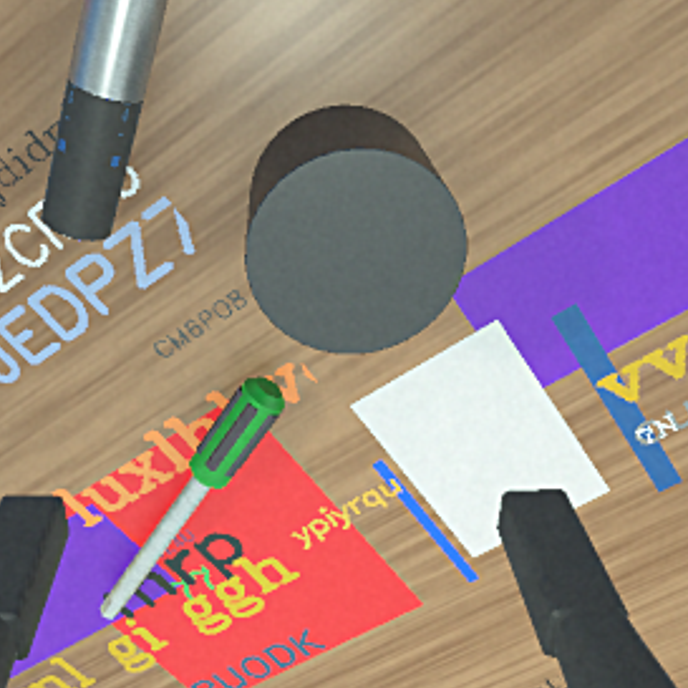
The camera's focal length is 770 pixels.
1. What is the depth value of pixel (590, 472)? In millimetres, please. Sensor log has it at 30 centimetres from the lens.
Pixel (590, 472) has a depth from the camera of 300 millimetres.
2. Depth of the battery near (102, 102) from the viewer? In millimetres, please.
The distance between the lens and the battery near (102, 102) is 199 millimetres.
